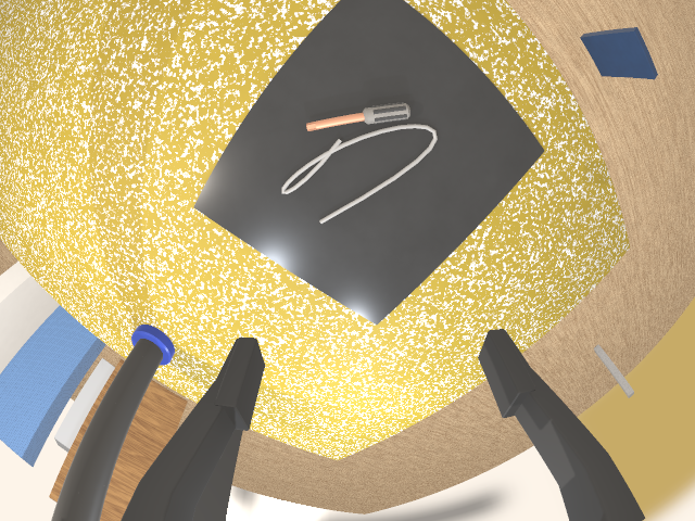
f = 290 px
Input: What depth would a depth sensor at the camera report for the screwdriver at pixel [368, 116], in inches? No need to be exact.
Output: 11 inches
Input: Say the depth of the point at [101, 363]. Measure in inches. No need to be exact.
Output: 68 inches
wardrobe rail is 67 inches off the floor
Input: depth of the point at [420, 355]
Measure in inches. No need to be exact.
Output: 19 inches
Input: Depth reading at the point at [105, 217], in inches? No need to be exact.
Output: 13 inches
